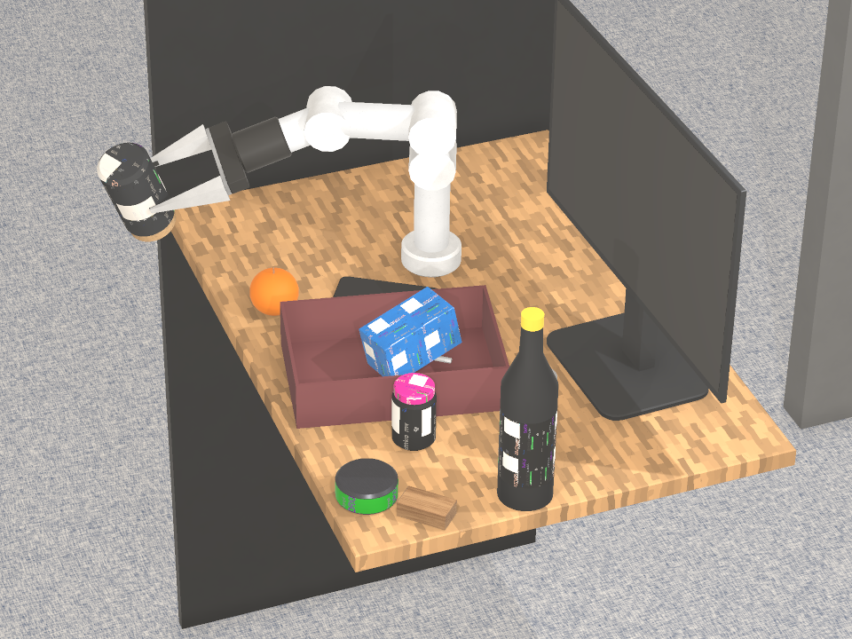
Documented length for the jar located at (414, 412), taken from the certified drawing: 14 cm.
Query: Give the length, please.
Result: 14 cm
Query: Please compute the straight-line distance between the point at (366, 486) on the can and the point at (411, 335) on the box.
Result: 37 cm
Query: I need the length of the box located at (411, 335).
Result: 19 cm
